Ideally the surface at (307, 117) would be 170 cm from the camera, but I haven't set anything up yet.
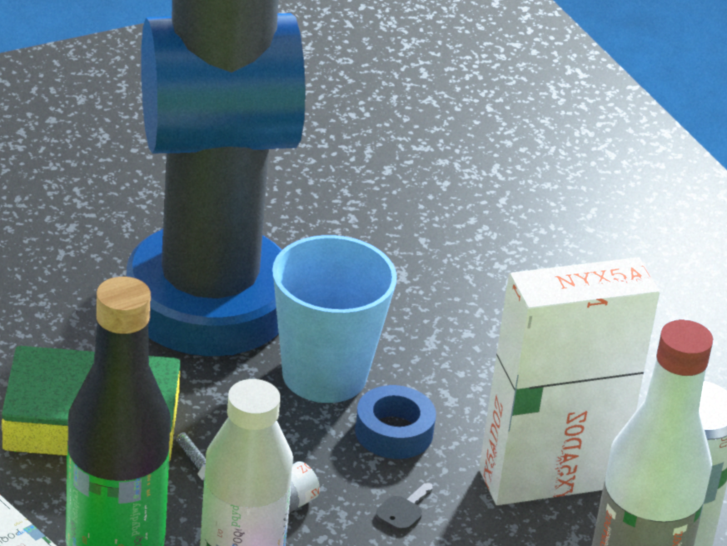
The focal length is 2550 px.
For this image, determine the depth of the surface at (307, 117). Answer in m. 1.99 m from the camera.
